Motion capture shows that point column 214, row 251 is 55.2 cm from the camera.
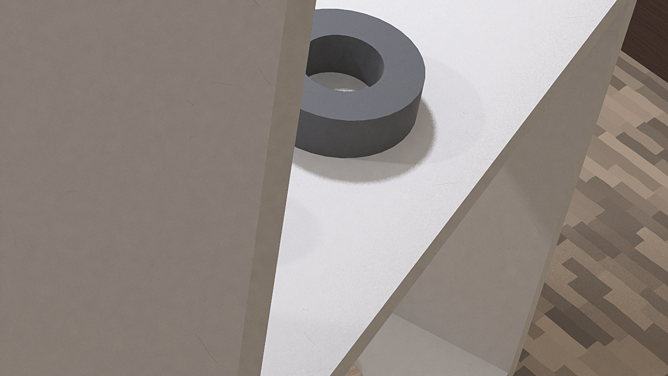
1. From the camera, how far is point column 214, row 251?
55.2 cm
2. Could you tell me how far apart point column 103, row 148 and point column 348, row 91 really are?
around 32 cm
